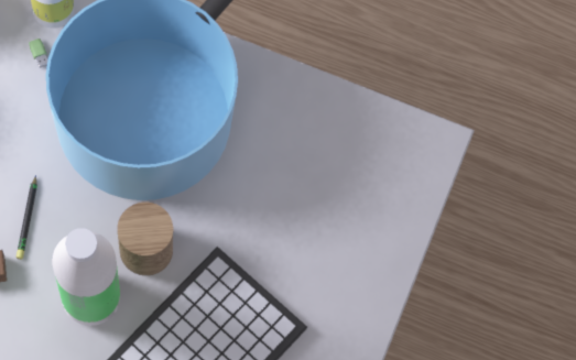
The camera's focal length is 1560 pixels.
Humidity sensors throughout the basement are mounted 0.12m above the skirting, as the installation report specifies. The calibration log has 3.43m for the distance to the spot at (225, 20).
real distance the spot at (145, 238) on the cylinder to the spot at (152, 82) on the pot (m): 0.28
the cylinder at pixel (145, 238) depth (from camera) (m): 2.07
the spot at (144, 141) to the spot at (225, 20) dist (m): 1.25
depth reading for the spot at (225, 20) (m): 3.43
